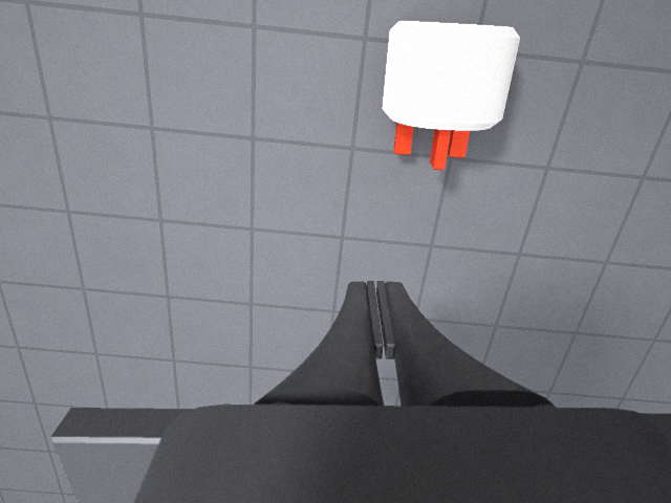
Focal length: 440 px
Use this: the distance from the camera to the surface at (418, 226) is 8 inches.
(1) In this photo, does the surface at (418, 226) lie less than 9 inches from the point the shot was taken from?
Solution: Yes
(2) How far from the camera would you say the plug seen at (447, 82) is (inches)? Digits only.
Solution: 5
